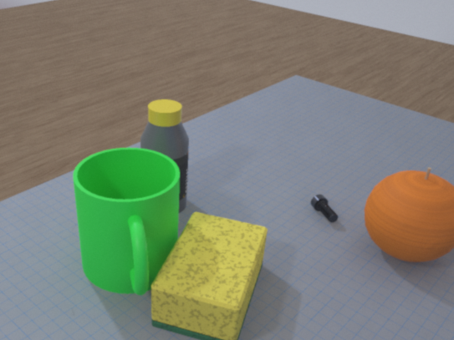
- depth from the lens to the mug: 14.2 in.
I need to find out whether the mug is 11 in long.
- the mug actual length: 4.6 in.
